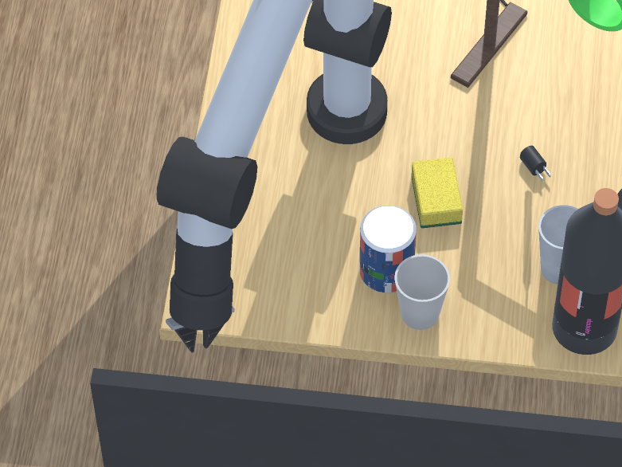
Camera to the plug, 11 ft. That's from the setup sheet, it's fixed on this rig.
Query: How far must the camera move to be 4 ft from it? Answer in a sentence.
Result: It works out to 7 ft.
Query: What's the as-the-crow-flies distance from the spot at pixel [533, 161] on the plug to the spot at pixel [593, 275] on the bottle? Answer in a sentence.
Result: It comes to 1 ft.
